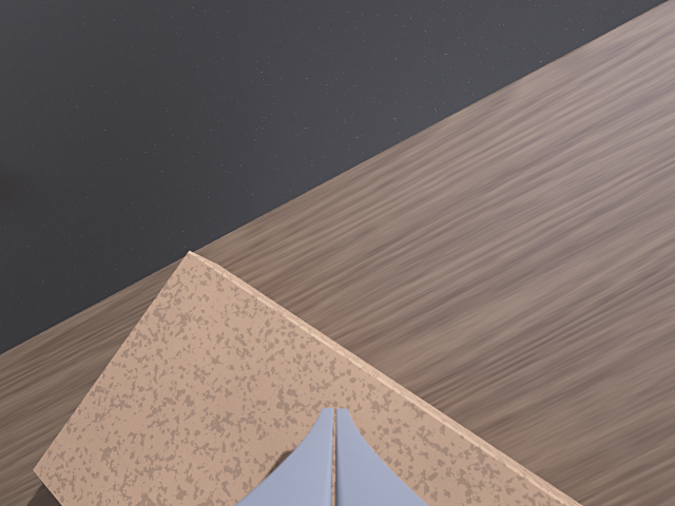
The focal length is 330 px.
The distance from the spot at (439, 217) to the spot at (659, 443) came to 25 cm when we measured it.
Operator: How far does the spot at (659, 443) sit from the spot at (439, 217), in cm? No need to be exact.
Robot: 25 cm.
